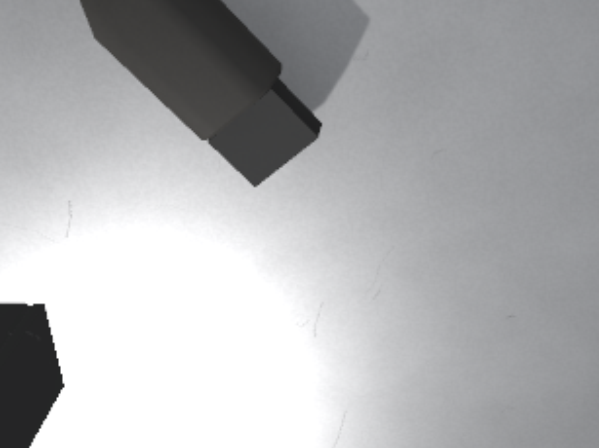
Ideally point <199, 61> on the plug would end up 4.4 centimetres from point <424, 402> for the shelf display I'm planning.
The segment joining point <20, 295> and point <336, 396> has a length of 7.1 centimetres.
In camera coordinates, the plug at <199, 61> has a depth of 12.8 centimetres.
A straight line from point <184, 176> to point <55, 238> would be 3.1 centimetres long.
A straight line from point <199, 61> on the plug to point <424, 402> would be 9.6 centimetres long.
